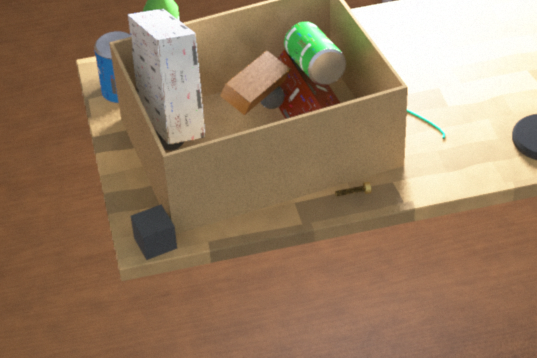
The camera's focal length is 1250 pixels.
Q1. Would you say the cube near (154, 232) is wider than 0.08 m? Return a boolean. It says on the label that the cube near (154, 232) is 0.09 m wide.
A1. true

